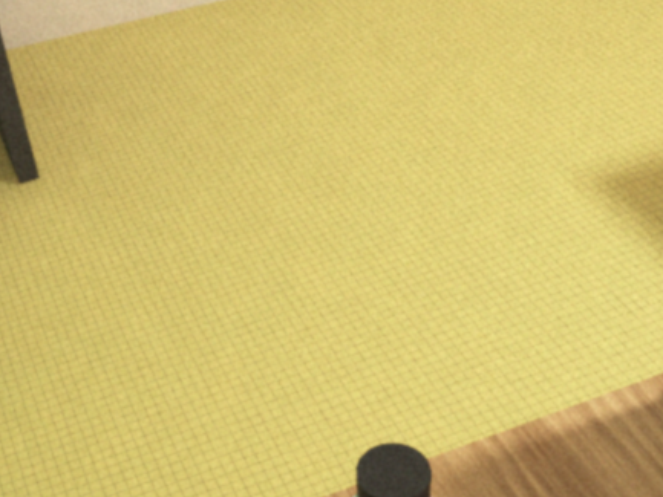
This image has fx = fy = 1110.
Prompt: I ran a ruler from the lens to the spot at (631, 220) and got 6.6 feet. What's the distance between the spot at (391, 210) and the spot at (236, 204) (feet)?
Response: 0.9 feet

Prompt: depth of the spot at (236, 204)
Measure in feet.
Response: The camera is 6.9 feet from the spot at (236, 204).

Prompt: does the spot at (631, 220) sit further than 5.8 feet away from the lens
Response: yes

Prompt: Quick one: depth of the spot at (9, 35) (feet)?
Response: The camera is 8.5 feet from the spot at (9, 35).

